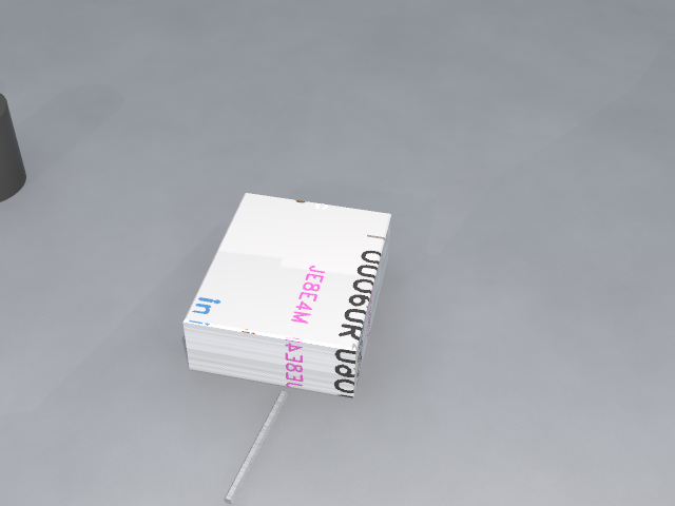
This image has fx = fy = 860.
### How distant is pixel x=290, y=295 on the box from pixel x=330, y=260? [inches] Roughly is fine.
1

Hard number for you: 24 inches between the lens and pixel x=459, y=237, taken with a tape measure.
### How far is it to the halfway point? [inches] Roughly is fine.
12

